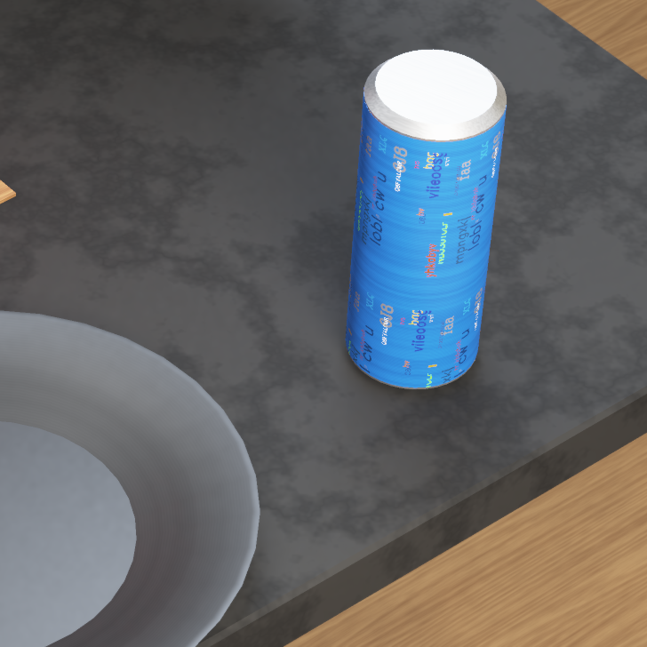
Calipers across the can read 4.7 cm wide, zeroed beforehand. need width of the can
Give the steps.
True span = 4.7 cm (as stated)
There's nothing to calculate: the width is 4.7 cm.
